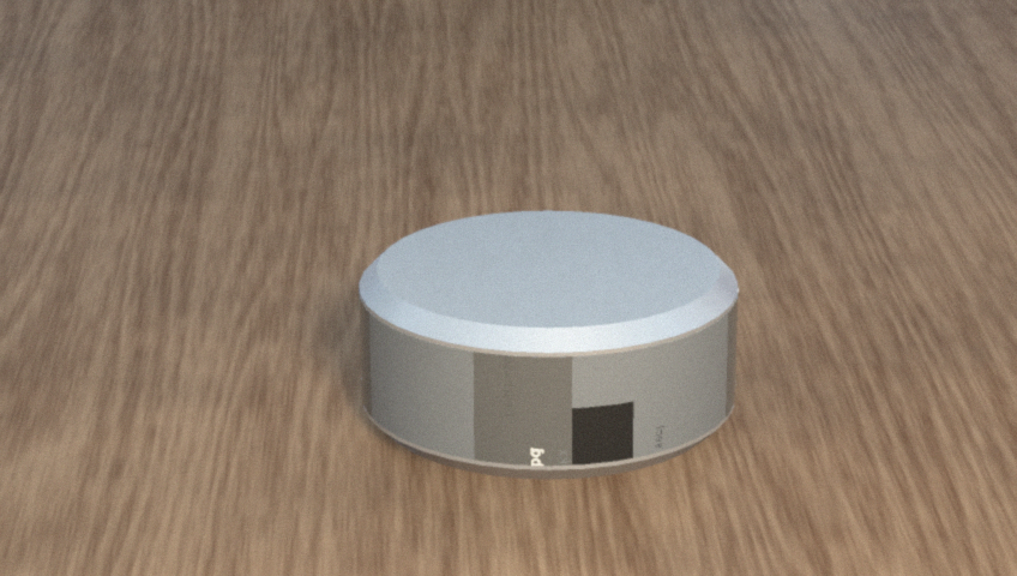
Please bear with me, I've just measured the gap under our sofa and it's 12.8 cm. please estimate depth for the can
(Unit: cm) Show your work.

Physical size: about 8.3 cm
Opposite edges: (360, 345), (735, 345)
Size in pixels = 735 - 360 = 375 px
Focal length: about 2820 px
Distance from the camera = focal length * physical size / size in pixels = 2820 * 8.3 / 375 = 62.4 cm
